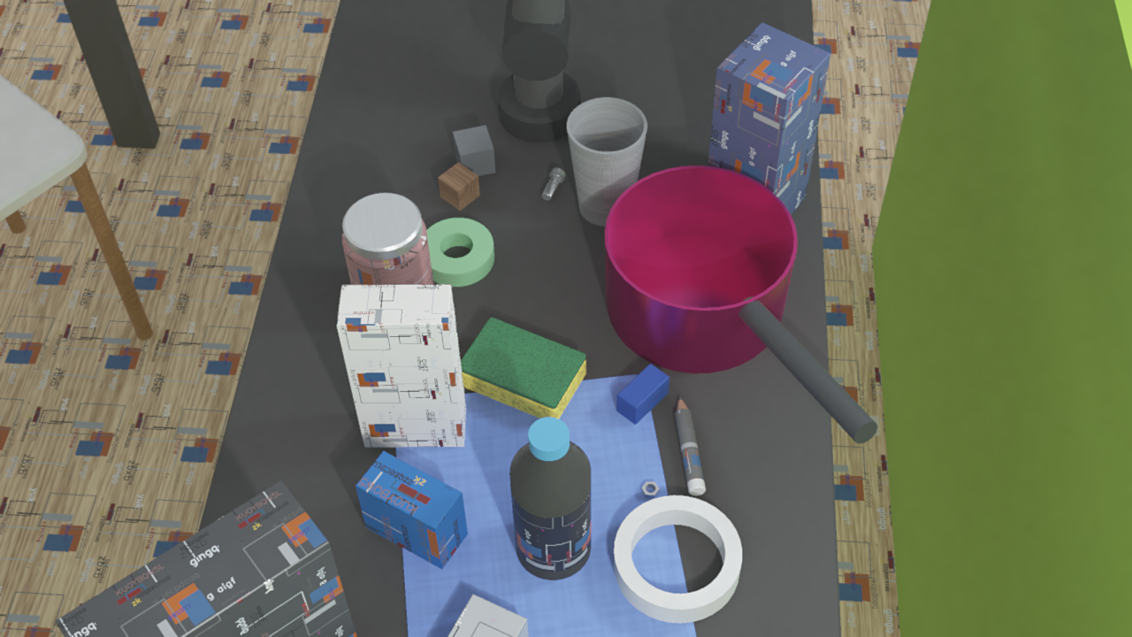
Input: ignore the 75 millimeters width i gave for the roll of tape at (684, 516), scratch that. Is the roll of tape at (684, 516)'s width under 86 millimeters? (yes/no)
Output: No
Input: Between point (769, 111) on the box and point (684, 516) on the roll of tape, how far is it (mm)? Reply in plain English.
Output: The straight-line distance between point (684, 516) on the roll of tape and point (769, 111) on the box is 362 millimeters.
